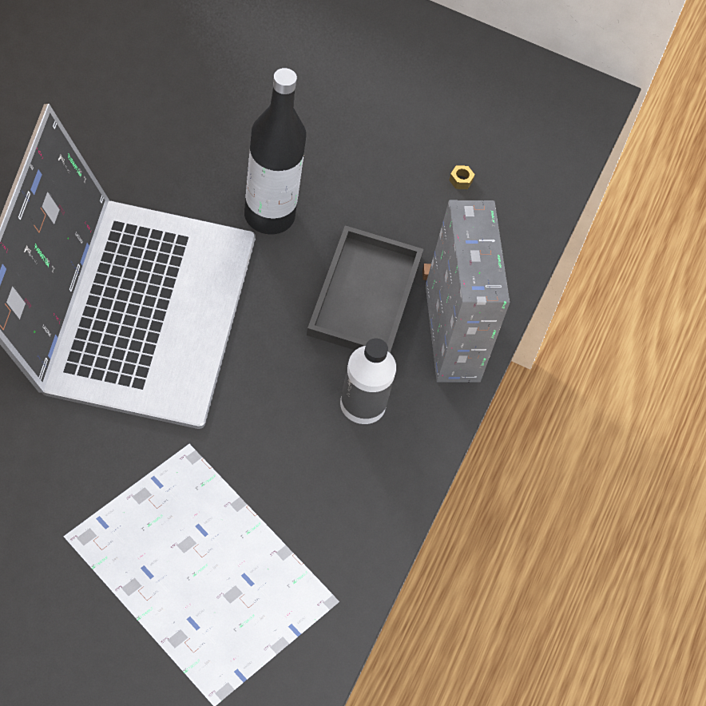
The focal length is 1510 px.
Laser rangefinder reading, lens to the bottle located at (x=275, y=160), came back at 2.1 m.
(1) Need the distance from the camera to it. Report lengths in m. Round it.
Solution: 2.1 m.
